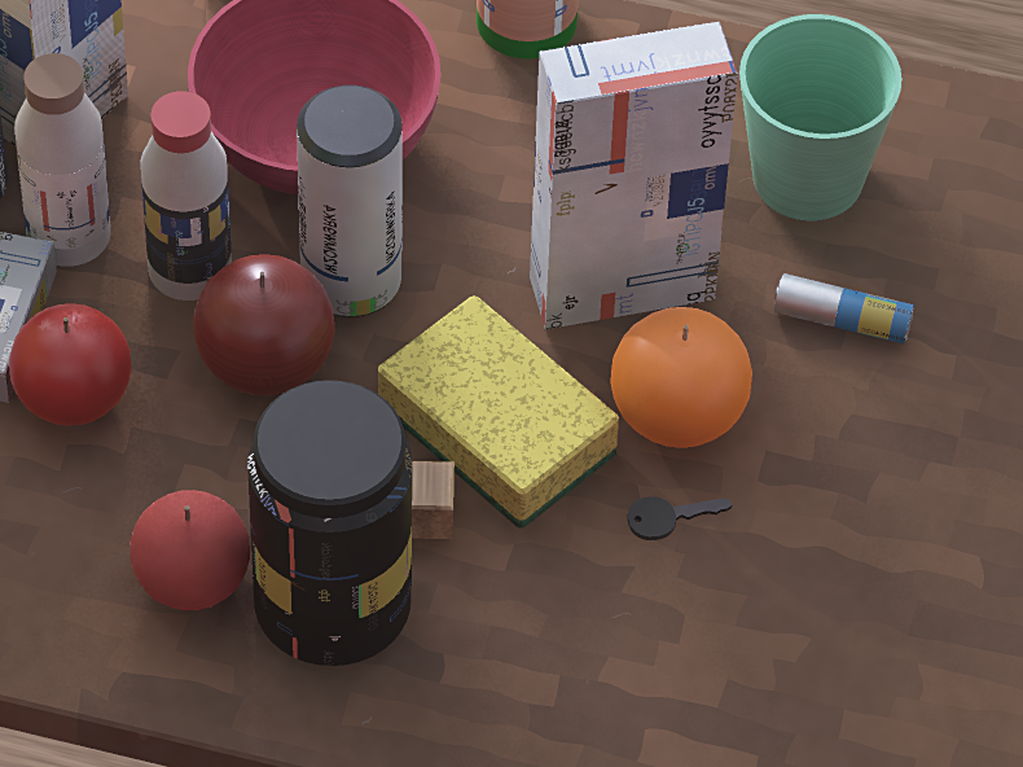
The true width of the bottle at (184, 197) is 4 centimetres.
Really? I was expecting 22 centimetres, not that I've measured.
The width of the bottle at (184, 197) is 4 centimetres.
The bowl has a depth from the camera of 234 centimetres.
